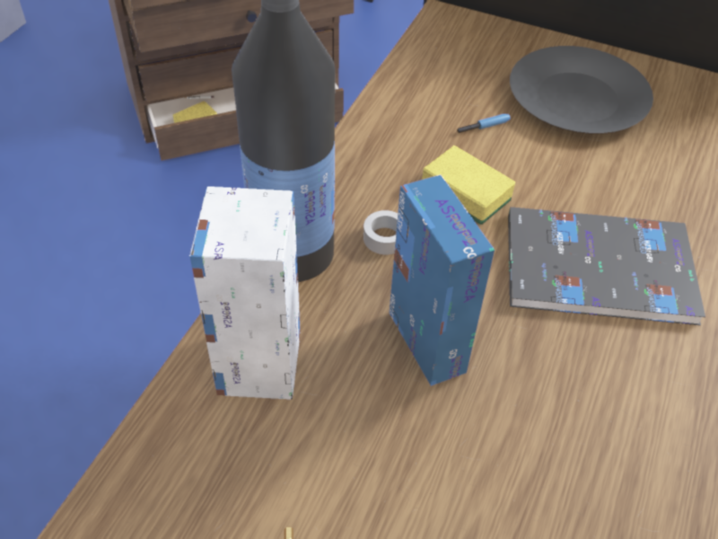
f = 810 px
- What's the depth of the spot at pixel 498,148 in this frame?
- 989 mm
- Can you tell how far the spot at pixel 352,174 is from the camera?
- 951 mm
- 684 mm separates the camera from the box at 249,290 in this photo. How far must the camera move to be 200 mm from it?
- 484 mm
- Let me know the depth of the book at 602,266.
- 918 mm
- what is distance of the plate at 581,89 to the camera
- 1150 mm
